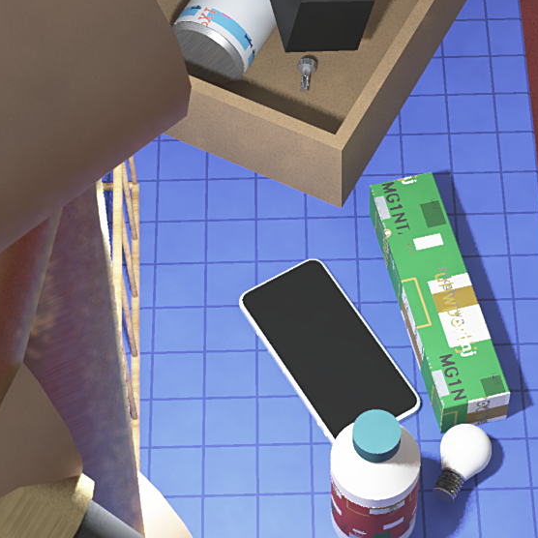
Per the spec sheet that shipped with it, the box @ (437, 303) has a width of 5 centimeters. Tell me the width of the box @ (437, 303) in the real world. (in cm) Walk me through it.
Actual size ≈ 5.0 cm, as given
No estimate is needed, so the answer is 5.0 cm.
